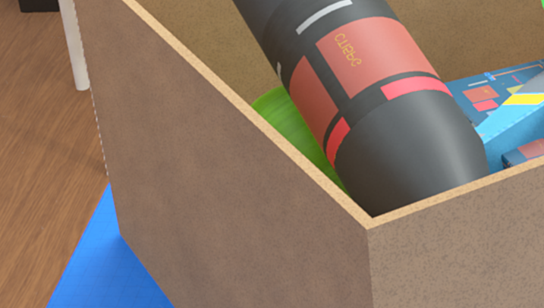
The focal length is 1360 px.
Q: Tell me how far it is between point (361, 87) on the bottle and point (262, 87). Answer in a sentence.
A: The 3D distance between point (361, 87) on the bottle and point (262, 87) comes to 177 mm.
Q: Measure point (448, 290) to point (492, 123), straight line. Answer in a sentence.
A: The 3D distance between point (448, 290) and point (492, 123) comes to 223 mm.
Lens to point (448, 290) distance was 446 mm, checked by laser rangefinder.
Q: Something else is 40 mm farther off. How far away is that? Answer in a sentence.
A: That would be 486 mm.
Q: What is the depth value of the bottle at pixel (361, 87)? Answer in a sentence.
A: The z-distance from the camera to the bottle at pixel (361, 87) is 568 mm.
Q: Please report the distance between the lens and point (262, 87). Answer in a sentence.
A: The distance from the camera to point (262, 87) is 739 mm.
